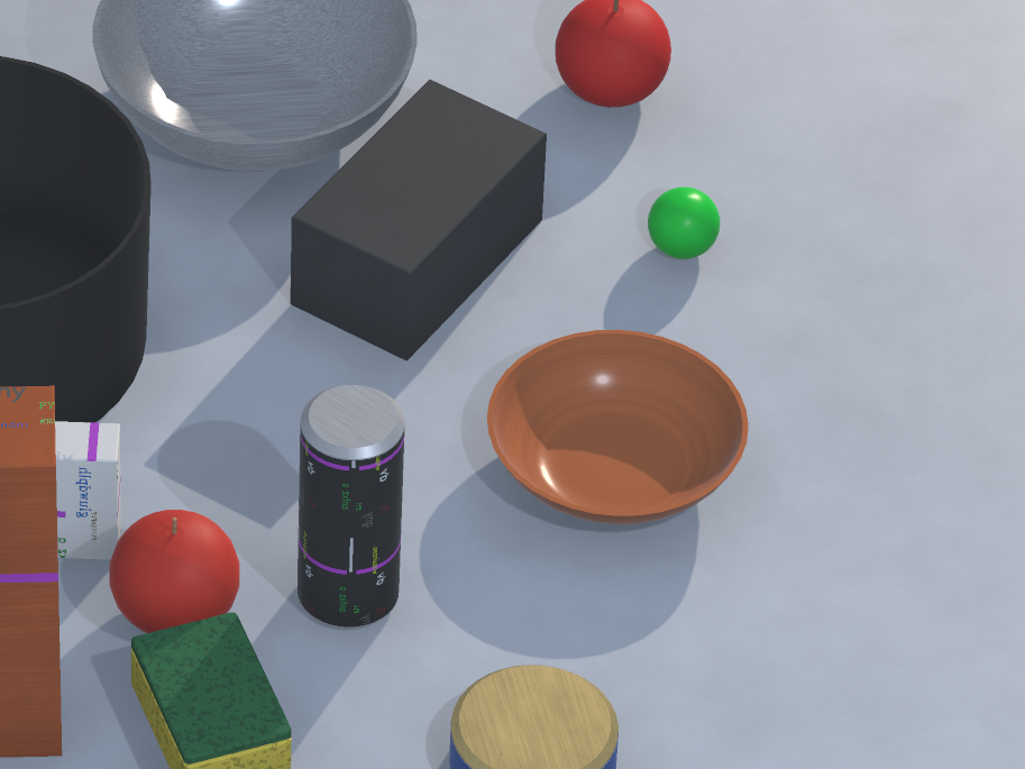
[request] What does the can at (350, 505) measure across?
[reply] 5 cm
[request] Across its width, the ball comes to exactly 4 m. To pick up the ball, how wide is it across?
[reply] Roughly 4 cm. The 4 m figure must have the wrong number or unit.
